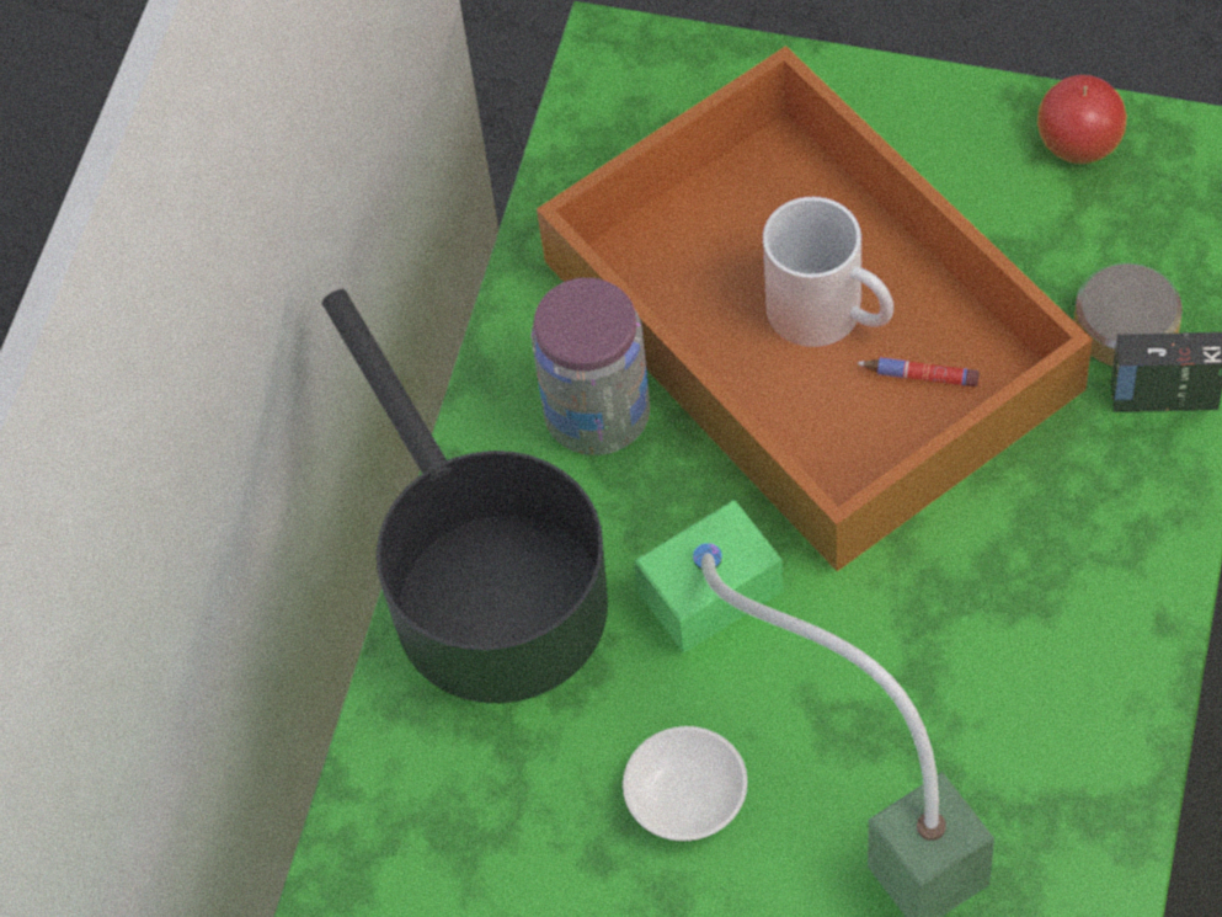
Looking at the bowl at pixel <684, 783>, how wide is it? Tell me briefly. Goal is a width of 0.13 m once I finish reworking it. 0.09 m
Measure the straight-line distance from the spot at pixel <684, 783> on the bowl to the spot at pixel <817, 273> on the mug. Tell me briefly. Estimated: 0.47 m.
